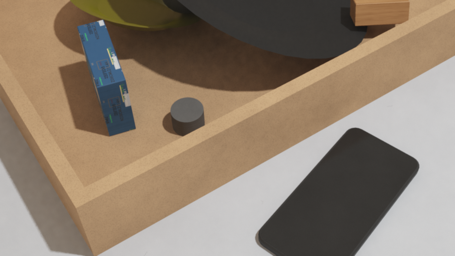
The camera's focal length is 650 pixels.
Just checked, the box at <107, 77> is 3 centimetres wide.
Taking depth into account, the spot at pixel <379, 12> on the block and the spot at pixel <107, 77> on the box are 31 centimetres apart.
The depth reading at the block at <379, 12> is 73 centimetres.
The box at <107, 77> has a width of 3 centimetres.
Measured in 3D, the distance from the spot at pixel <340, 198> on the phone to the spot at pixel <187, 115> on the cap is 17 centimetres.
